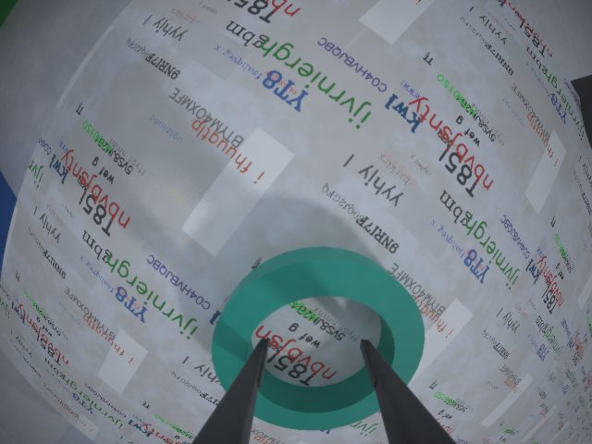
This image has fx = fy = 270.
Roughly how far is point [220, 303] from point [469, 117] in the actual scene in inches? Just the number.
7.1
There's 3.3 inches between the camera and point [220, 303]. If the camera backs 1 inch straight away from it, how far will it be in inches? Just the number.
4.3
